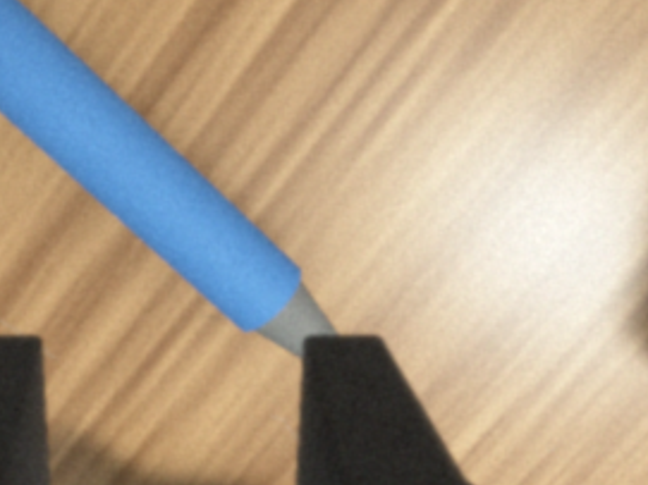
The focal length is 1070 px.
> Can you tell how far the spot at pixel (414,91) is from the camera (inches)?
7.7
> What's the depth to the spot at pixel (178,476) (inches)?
8.5
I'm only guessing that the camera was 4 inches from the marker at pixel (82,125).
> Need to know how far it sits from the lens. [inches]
6.8
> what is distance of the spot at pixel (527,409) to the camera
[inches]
8.8
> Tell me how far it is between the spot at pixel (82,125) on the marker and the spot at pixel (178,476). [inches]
3.2
